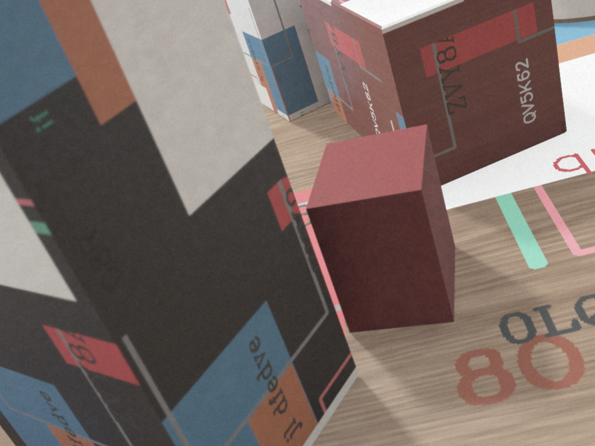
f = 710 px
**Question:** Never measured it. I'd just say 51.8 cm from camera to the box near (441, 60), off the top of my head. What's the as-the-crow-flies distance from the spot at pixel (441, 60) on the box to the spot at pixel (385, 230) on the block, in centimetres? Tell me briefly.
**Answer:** ~9.3 cm

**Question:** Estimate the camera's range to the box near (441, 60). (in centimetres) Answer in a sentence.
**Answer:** It's about 27.3 cm away.

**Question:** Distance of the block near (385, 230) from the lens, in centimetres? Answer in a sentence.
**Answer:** That's 21.2 cm.

